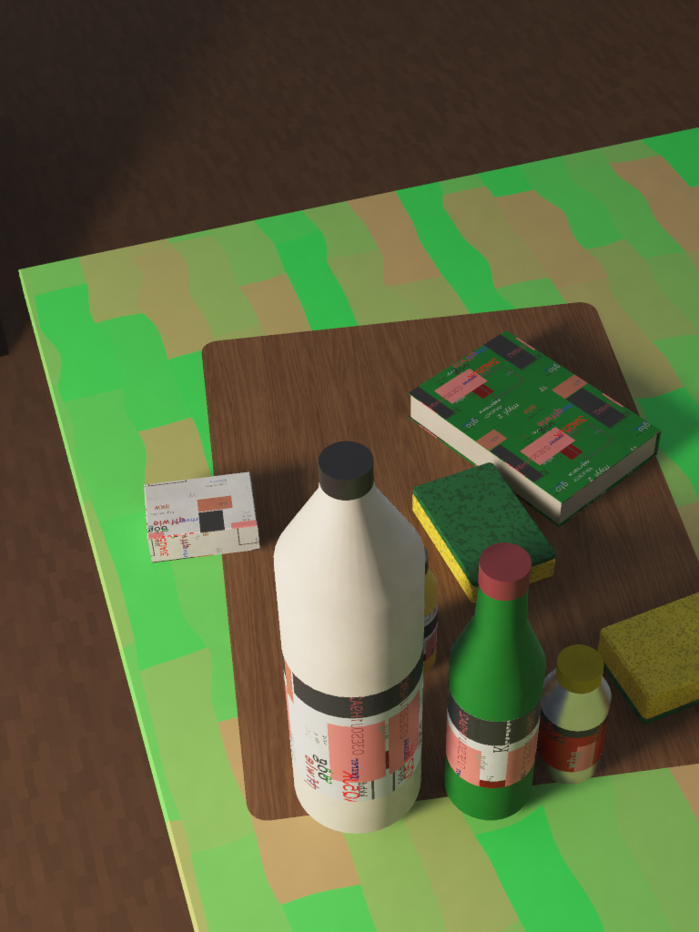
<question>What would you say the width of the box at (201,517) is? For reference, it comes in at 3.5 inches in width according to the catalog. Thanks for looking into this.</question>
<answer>3.5 inches</answer>
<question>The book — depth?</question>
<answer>49.6 inches</answer>
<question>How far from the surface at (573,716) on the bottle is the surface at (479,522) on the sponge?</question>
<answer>9.4 inches</answer>
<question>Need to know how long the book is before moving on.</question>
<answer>7.3 inches</answer>
